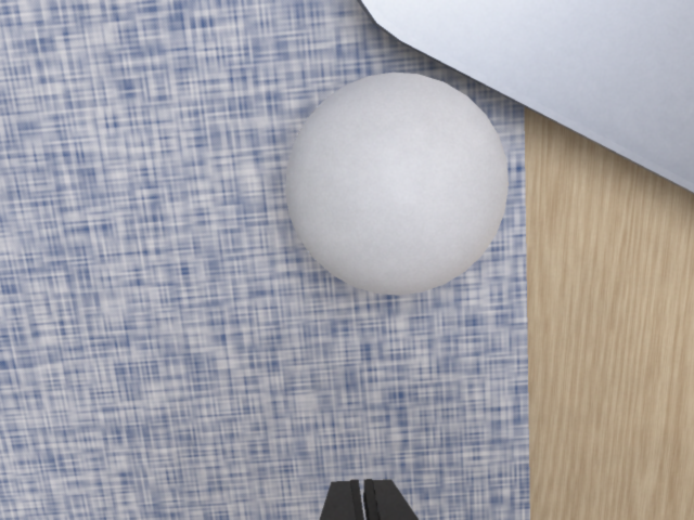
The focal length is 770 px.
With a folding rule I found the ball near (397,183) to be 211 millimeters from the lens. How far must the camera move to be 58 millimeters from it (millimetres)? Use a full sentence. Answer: Going by the figure you gave, it's 153 millimeters.
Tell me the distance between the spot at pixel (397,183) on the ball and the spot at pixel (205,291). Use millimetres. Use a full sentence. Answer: In the real scene, the spot at pixel (397,183) on the ball and the spot at pixel (205,291) are separated by 109 millimeters, point to point.
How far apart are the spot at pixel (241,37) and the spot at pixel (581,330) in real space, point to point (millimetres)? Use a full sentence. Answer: The 3D distance between the spot at pixel (241,37) and the spot at pixel (581,330) comes to 167 millimeters.
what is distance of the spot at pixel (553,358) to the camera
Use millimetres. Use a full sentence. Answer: The camera sees the spot at pixel (553,358) at a depth of 304 millimeters.
